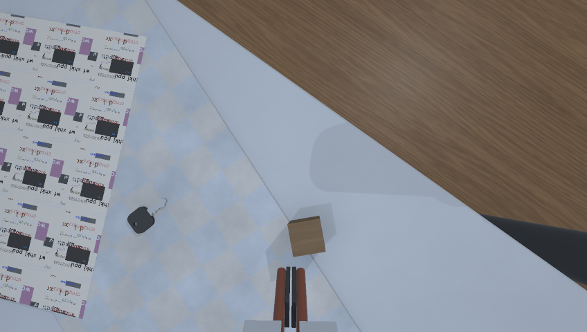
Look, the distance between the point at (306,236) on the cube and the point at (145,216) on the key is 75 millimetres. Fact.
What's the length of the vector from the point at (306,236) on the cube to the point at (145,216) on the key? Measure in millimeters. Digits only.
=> 75
